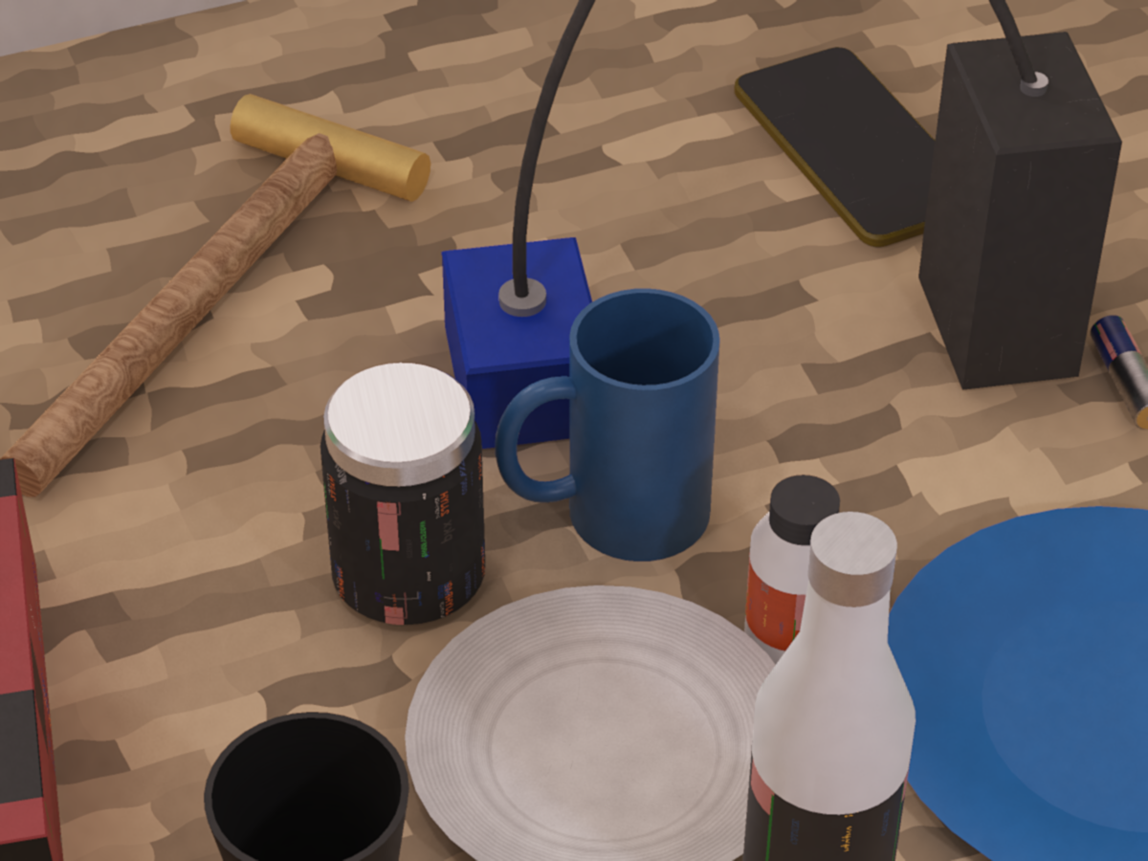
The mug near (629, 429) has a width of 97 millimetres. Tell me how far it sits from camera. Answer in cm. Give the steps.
Physical size = 9.7 cm (as stated)
Edge pixels: (502, 417), (715, 428)
Size in the image = √((715 − 502)² + (428 − 417)²) = 213 px
Focal length ≈ 2670 px
Distance from the camera = focal length × physical size ÷ size in the image = 2670 × 9.7 ÷ 213 = 121.6 cm
